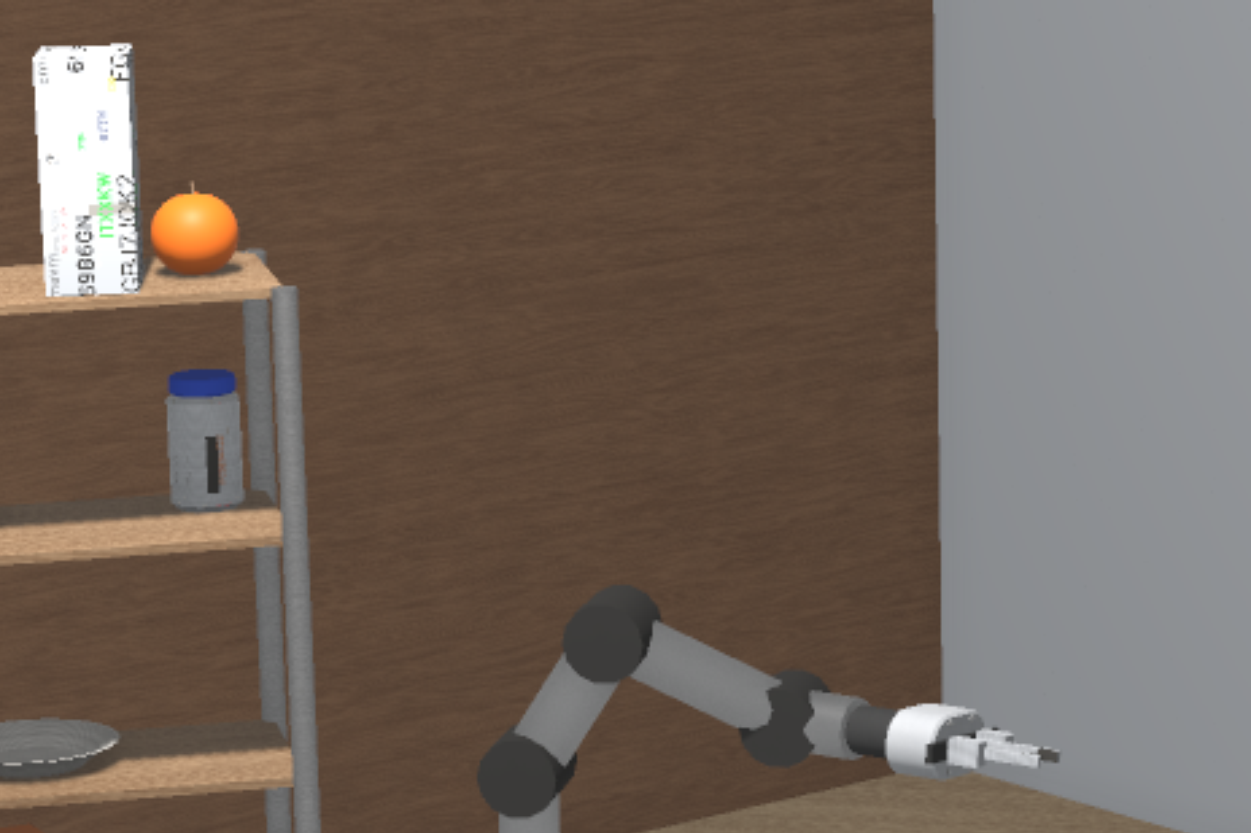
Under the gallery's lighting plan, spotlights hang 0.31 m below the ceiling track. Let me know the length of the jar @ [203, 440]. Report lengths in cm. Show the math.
Distance from the camera ≈ 407.5 cm
Edge pixels: (204, 370), (204, 510)
Size in the image = 510 − 370 = 140 px
Focal length ≈ 4930 px
True size = distance from the camera × size in the image ÷ focal length = 407.5 × 140 ÷ 4930 = 11.6 cm
